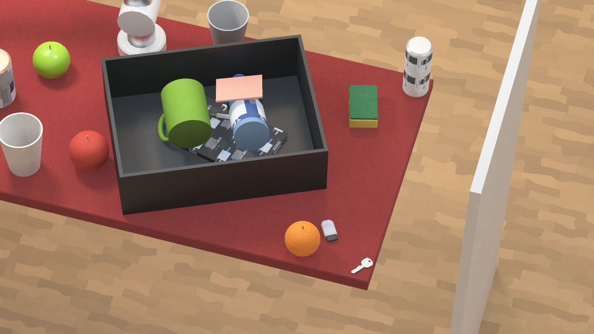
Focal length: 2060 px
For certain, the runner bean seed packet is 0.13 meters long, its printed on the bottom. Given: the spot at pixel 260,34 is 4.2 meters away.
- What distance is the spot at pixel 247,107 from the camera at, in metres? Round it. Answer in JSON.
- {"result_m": 3.3}
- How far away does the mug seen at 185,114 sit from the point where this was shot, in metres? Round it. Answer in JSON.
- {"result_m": 3.3}
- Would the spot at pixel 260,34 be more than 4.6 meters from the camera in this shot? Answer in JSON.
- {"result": false}
